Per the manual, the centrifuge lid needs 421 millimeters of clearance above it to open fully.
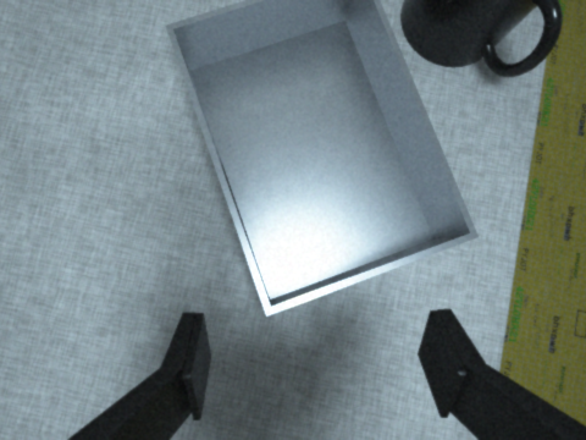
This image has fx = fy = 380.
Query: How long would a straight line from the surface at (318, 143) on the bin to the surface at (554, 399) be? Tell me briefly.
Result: Roughly 1118 millimeters.
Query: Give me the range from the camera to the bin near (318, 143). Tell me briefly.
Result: Its depth is about 320 millimeters.
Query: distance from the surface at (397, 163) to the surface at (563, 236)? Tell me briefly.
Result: About 1021 millimeters, straight-line.
